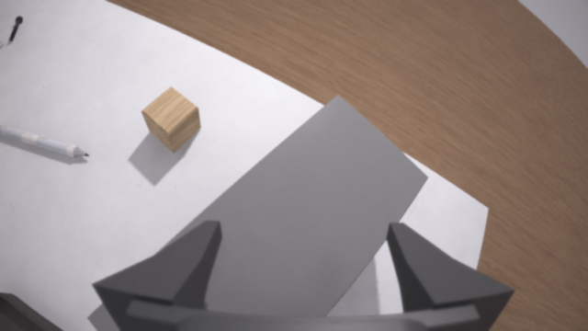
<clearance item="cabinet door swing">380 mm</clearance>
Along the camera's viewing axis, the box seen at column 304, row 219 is 152 mm out.
